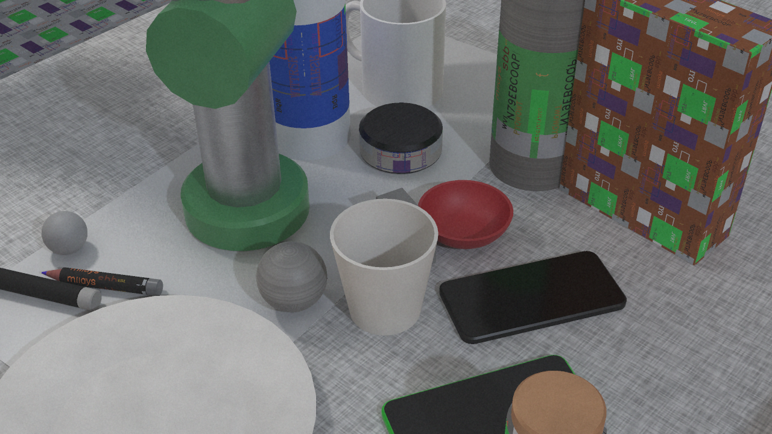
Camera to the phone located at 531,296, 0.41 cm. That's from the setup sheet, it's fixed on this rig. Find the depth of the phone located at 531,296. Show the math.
0.41 cm can't be right, so I'll go by the picture.
Physical span ~ 15.0 cm
Endpoints: (449, 315), (612, 277)
Span in the image = sqrt((612 - 449)**2 + (315 - 277)**2) = 167 px
Focal length ~ 960 px
Depth = focal length * physical span / span in the image = 960 * 15.0 / 167 = 86.2 cm
